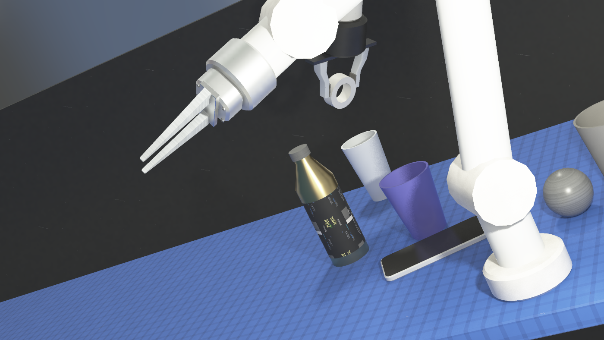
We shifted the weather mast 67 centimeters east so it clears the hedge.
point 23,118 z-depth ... 228.9 centimeters
